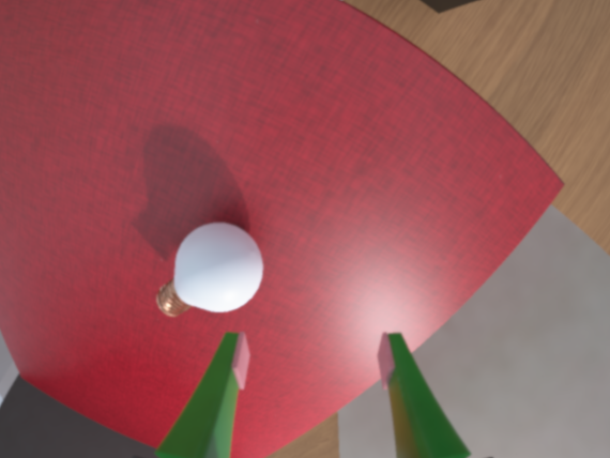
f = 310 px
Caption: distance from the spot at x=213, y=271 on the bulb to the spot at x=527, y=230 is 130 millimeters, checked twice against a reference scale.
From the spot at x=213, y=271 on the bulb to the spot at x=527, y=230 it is 130 millimeters.
